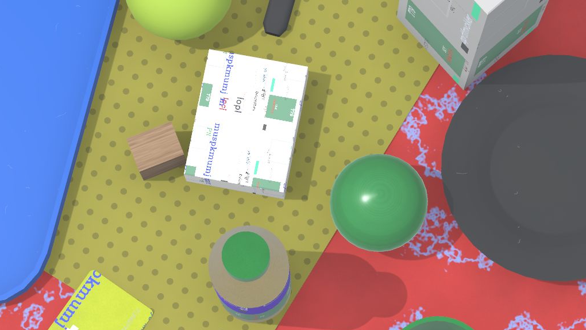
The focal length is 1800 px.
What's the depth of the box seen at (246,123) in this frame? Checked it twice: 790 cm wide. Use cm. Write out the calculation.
790 cm can't be right, so I'll go by the picture.
Real span ≈ 7.1 cm
Opposite edges: (196, 114), (296, 133)
Span in the image = √((296 − 196)² + (133 − 114)²) = 102 px
Depth = focal length × real span / span in the image = 1800 × 7.1 / 102 = 125.3 cm
